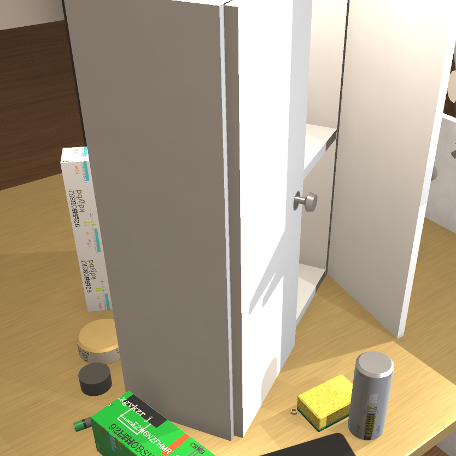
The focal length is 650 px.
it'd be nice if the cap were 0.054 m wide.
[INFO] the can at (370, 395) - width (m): 0.052
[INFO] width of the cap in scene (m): 0.046
